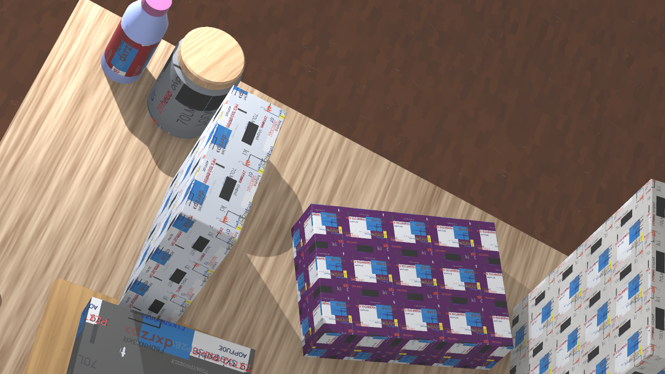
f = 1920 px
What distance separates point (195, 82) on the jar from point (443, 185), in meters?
1.22
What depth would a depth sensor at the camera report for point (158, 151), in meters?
2.08
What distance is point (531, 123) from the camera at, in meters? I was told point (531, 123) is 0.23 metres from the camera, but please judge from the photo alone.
3.32
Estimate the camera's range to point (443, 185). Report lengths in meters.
3.18
